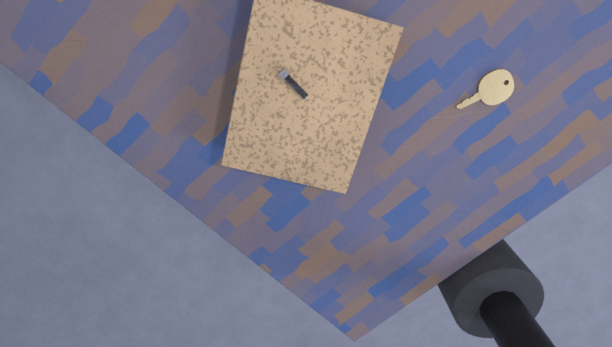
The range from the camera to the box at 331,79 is 27.3 cm.
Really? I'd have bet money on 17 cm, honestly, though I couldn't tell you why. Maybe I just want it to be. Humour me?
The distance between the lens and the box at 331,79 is 27.3 cm.
